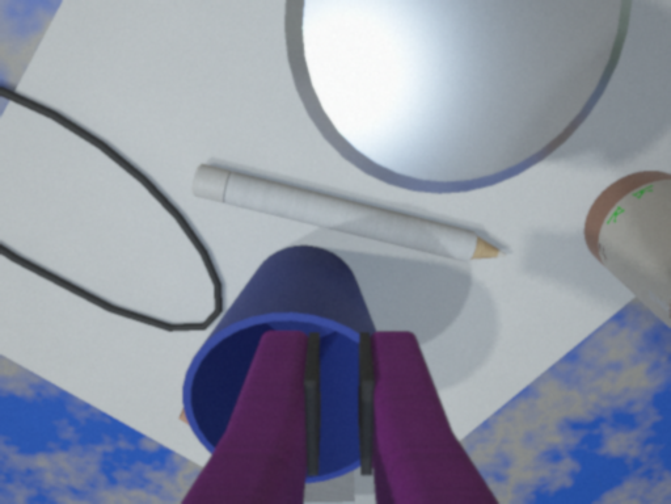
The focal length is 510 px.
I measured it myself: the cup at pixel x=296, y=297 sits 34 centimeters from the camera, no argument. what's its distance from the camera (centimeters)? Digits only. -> 34
